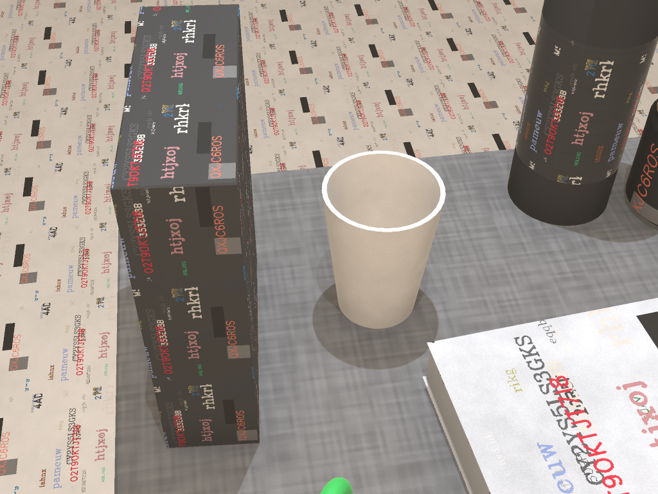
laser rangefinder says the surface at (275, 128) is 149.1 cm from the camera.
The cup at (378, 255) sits 43.2 cm from the camera.
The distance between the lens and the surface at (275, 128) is 149.1 cm.
